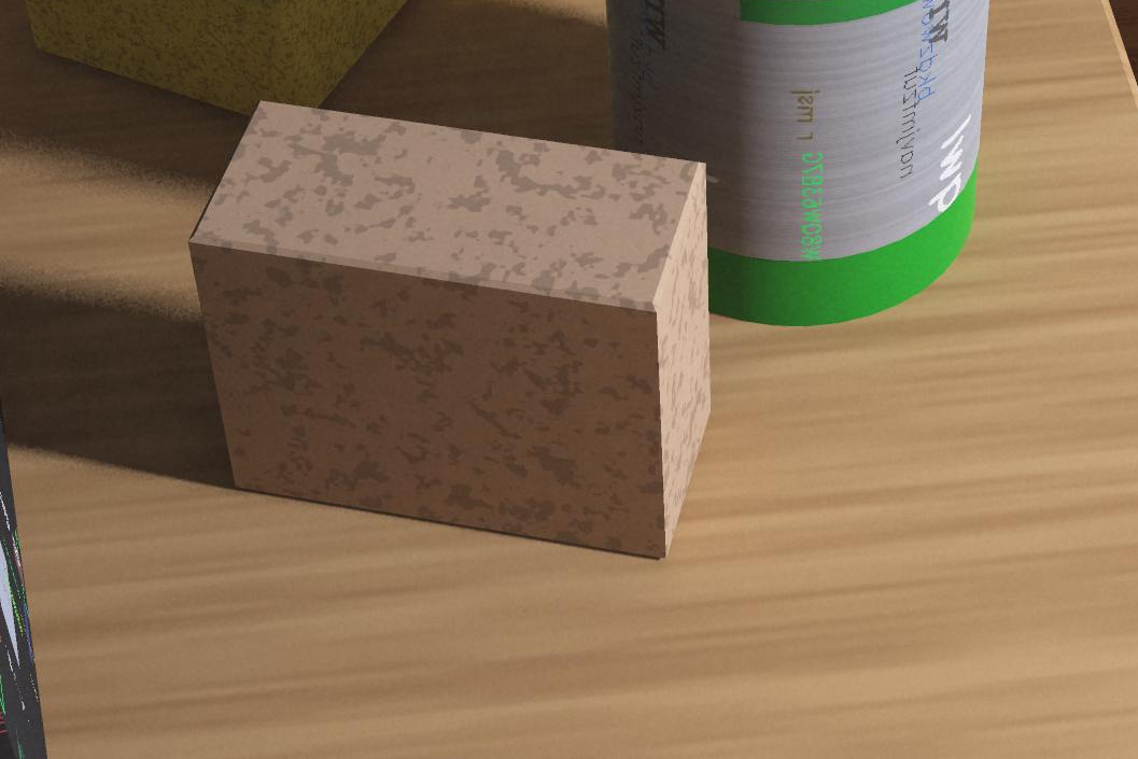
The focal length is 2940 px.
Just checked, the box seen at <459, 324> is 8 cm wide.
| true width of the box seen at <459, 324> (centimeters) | 8 |
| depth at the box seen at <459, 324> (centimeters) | 43 |
